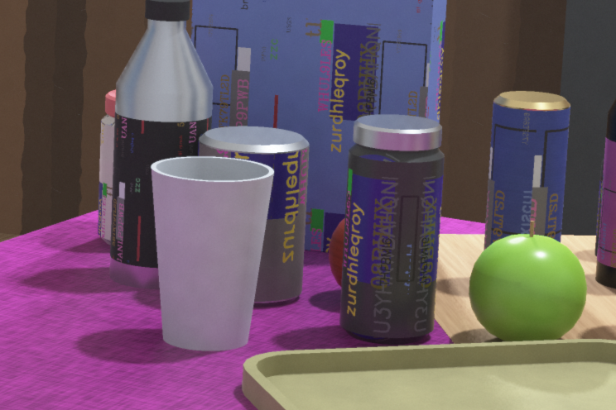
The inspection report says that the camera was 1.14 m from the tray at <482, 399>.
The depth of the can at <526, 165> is 1.33 m.
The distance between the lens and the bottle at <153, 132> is 1.3 m.
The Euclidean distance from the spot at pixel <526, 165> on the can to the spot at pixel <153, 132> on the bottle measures 0.2 m.
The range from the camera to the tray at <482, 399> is 1.14 m.
